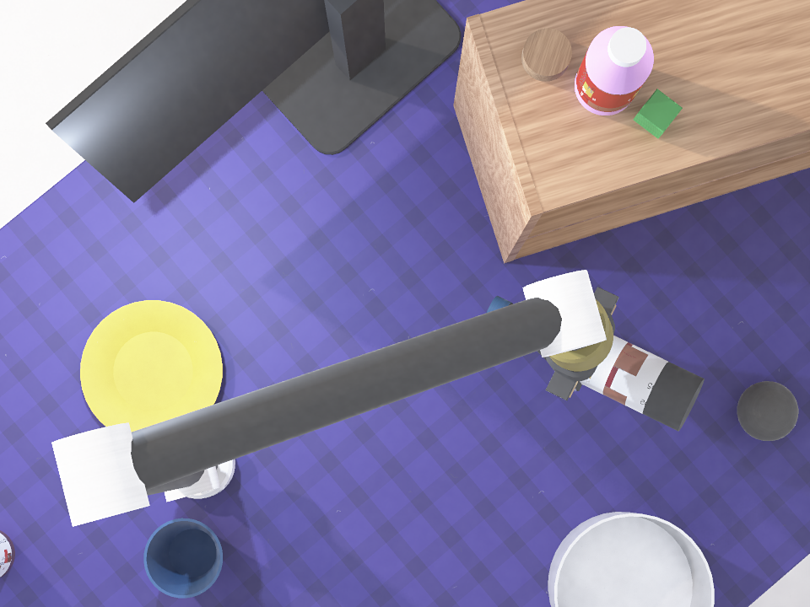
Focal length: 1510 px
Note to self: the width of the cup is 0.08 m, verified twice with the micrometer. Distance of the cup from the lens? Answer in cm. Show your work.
Physical size ≈ 8.0 cm (as stated)
Endpoints: (143, 558), (222, 558)
Size in the image = 222 - 143 = 79 px
Depth = focal length · physical size / size in the image = 1510 · 8.0 / 79 = 152.9 cm
